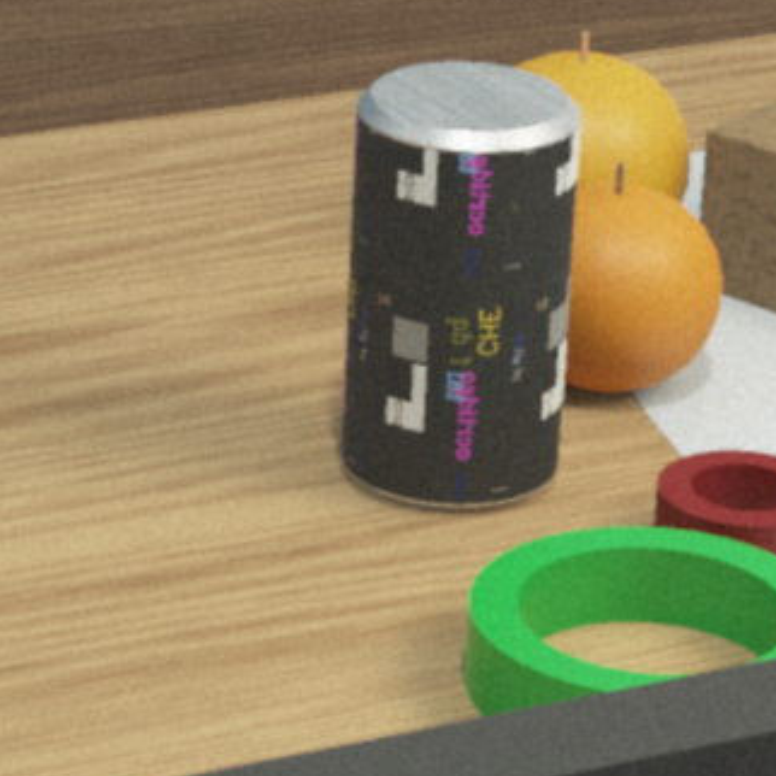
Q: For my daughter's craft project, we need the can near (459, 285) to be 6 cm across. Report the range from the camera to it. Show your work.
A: Real size ≈ 6.4 cm
Endpoints: (350, 282), (567, 292)
Apparent size = √((567 - 350)² + (292 - 282)²) = 217 px
Focal length ≈ 4540 px
Depth = focal length · real size / apparent size = 4540 · 6.4 / 217 = 133.9 cm
